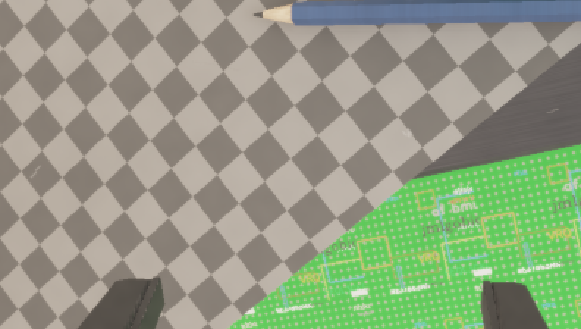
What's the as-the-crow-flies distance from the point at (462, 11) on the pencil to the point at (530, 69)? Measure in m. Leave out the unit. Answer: 0.029
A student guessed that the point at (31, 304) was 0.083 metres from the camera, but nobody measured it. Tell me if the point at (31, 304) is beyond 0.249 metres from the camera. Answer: yes
